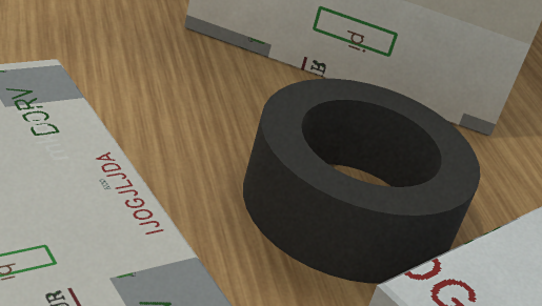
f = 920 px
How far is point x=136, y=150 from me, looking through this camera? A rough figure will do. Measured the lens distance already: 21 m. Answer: I think there's been a mix-up: it looks like 21 centimeters, not 21 m.
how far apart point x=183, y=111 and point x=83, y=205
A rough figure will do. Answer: around 8 centimeters
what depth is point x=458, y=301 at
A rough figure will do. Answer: around 16 centimeters
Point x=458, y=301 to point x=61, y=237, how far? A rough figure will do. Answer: around 7 centimeters
